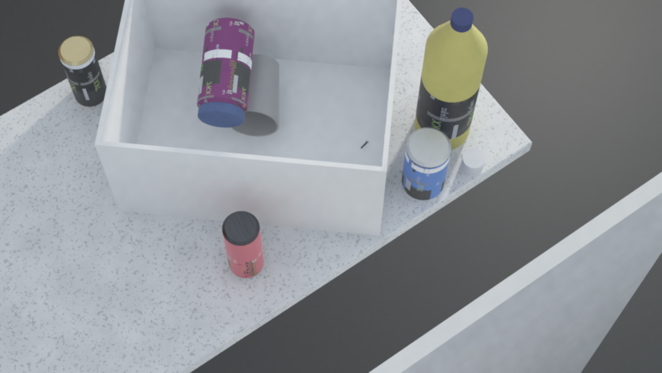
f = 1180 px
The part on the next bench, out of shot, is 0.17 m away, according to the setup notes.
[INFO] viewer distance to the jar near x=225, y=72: 1.74 m
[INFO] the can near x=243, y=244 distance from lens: 1.65 m
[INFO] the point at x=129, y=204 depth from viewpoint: 1.79 m
